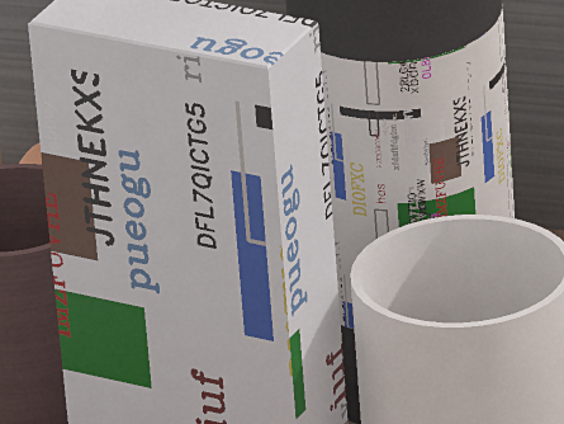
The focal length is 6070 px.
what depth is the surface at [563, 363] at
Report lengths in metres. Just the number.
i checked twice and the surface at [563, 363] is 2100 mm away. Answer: 2.1
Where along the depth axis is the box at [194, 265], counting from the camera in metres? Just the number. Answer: 2.08
